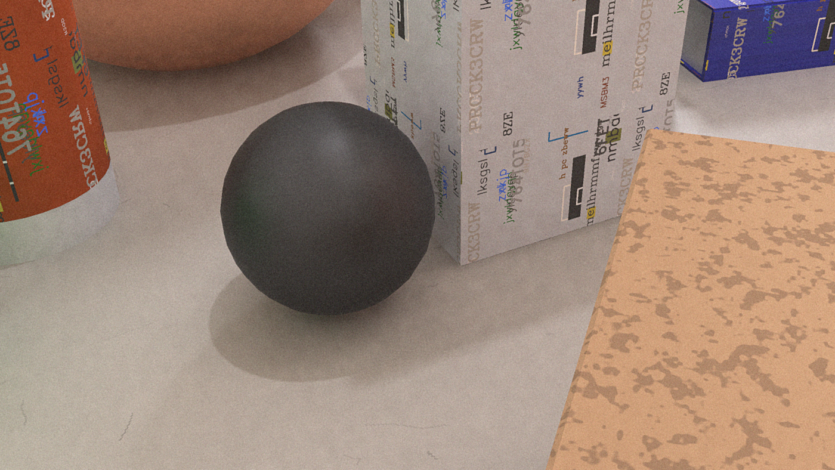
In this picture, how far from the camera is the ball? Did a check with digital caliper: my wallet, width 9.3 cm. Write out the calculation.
Real size ≈ 5.4 cm
Endpoints: (223, 229), (432, 187)
Size in pixels = √((432 - 223)² + (229 - 187)²) = 213 px
Focal length ≈ 900 px
Depth = focal length × real size / size in pixels = 900 × 5.4 / 213 = 22.8 cm
